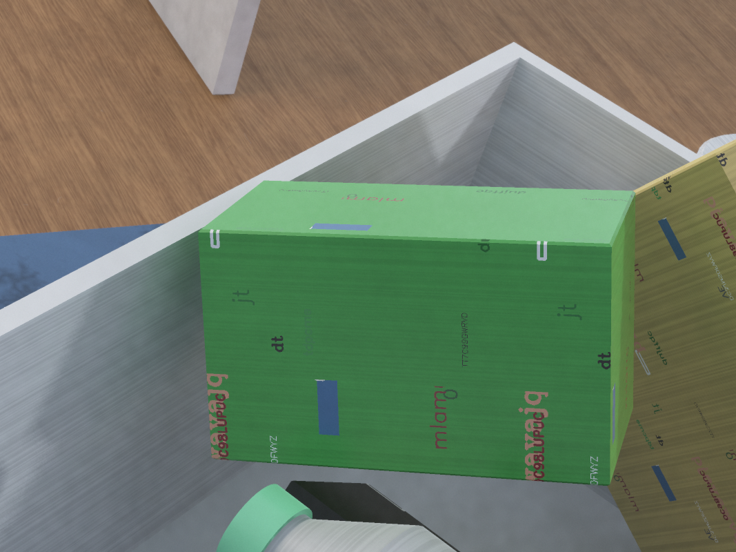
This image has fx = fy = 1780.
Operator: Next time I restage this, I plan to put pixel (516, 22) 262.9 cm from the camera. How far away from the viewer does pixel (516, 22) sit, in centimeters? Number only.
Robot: 259.5
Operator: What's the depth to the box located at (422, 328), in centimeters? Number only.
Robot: 53.8
